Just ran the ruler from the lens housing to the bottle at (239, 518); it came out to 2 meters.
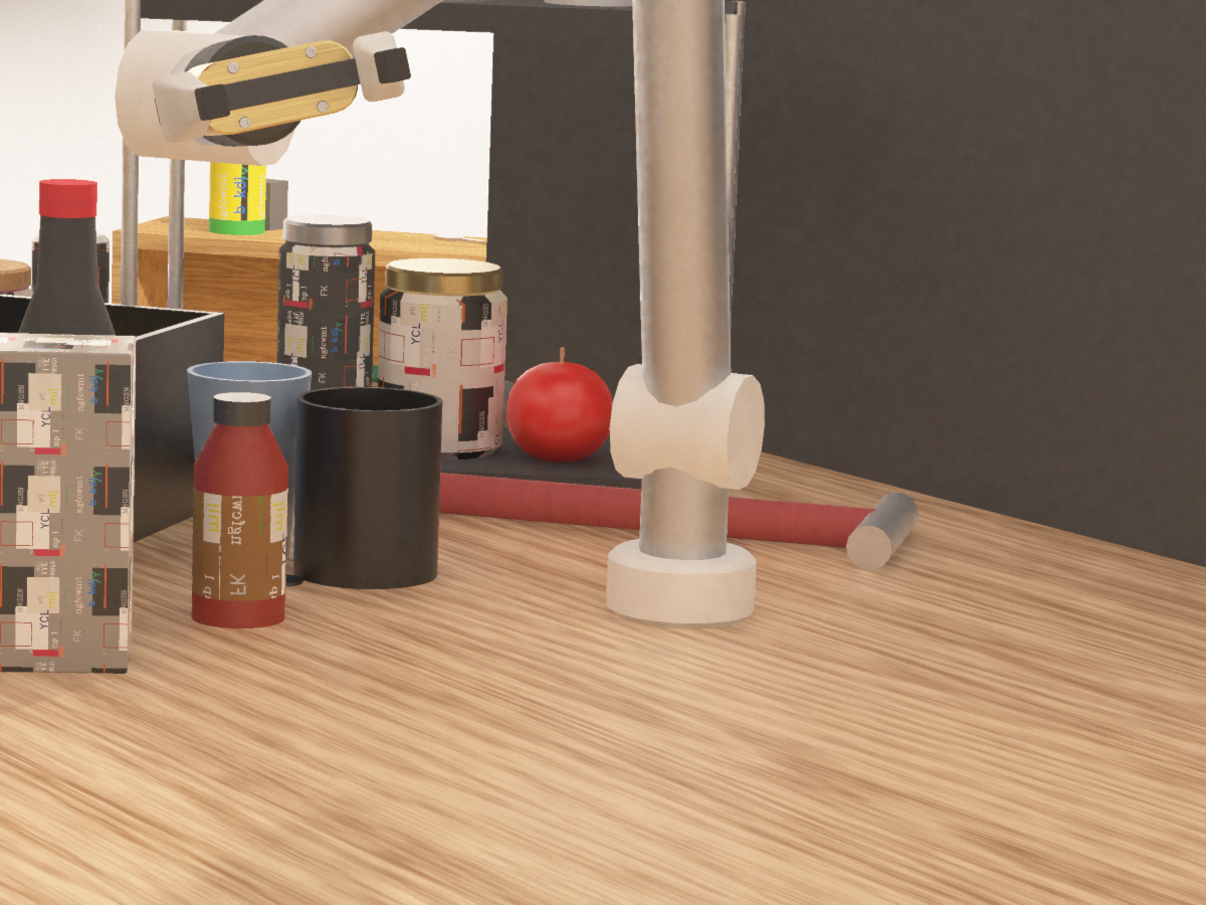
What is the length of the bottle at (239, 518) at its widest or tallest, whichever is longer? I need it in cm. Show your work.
Distance from the camera ≈ 200.0 cm (as stated)
Edge pixels: (238, 628), (242, 392)
Apparent size = √((242 − 238)² + (628 − 392)²) = 236 px
Focal length ≈ 3400 px
Real size = distance from the camera × apparent size ÷ focal length = 200.0 × 236 ÷ 3400 = 13.9 cm
